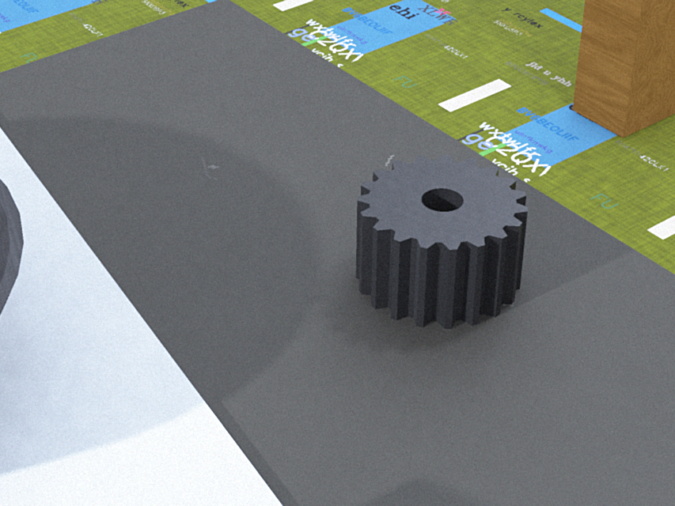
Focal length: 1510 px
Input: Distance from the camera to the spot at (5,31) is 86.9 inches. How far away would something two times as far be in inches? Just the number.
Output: 173.8
